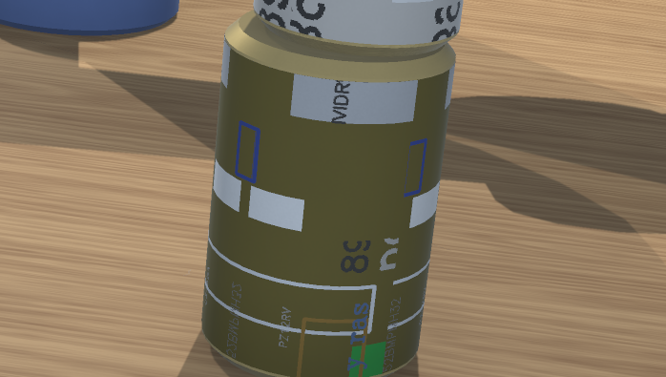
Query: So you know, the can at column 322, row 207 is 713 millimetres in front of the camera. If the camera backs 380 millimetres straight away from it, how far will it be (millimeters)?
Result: 1093 millimetres
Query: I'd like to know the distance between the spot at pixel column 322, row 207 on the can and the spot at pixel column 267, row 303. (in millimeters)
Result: Approx. 51 millimetres
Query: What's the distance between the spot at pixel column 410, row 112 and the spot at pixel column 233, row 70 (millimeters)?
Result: Approx. 75 millimetres
